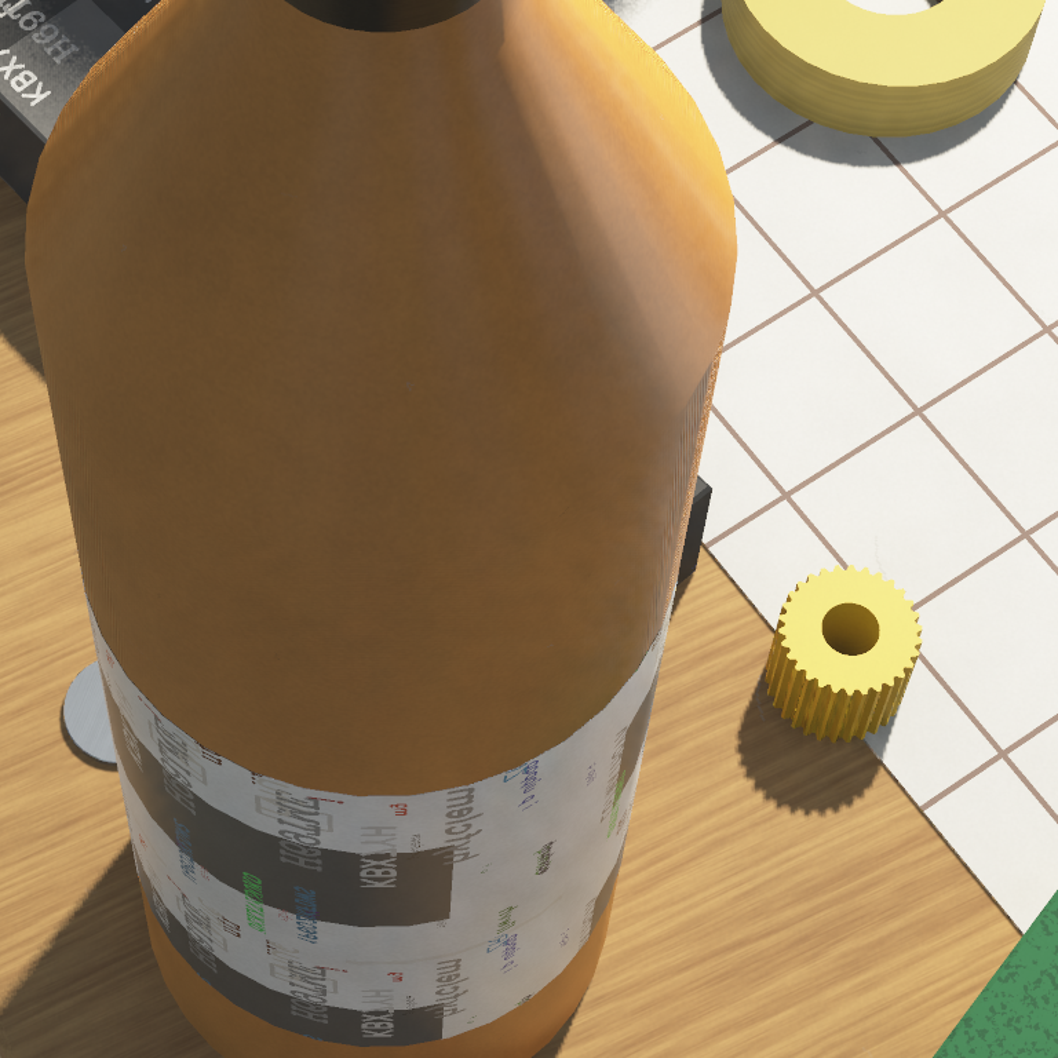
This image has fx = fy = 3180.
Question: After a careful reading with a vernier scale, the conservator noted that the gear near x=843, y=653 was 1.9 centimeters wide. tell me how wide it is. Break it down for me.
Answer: Real span ≈ 1.9 cm (from the question)
So the width is 1.9 cm.
